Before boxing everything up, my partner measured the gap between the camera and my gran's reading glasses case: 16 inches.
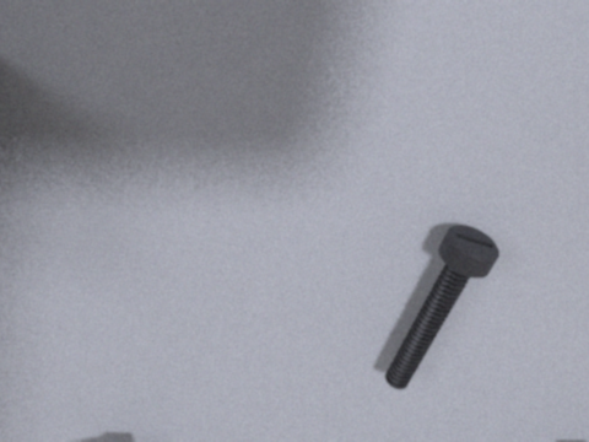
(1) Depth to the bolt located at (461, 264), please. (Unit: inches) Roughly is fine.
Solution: About 4 inches
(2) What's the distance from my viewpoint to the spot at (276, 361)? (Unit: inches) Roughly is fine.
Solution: About 4 inches
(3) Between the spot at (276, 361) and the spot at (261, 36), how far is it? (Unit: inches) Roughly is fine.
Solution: About 2 inches
